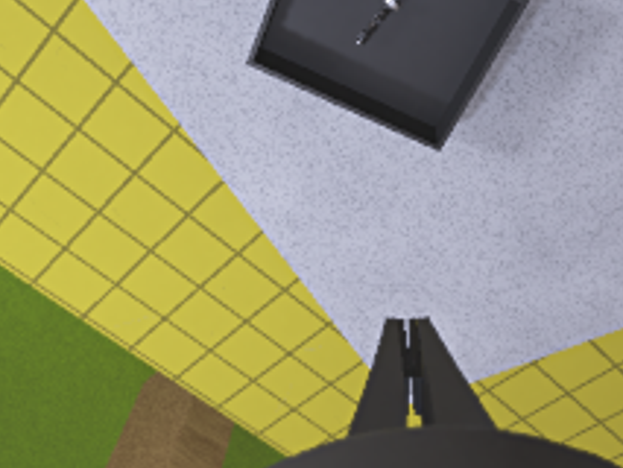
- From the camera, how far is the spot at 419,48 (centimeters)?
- 38.3cm
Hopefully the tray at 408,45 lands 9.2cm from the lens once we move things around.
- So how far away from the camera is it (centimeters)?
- 38.3cm
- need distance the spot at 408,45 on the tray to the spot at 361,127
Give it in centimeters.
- 6.2cm
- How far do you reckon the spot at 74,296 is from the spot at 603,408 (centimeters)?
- 43.9cm
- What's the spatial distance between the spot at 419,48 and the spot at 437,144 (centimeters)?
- 5.8cm
